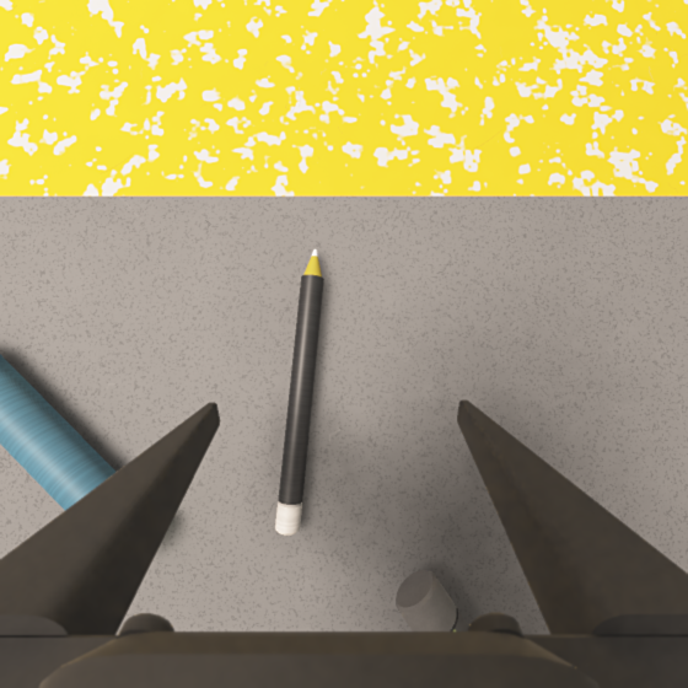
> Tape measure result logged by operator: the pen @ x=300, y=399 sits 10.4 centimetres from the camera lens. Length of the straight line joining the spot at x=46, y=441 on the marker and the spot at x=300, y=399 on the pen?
It comes to 7.1 centimetres.
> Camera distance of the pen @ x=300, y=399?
The answer is 10.4 centimetres.
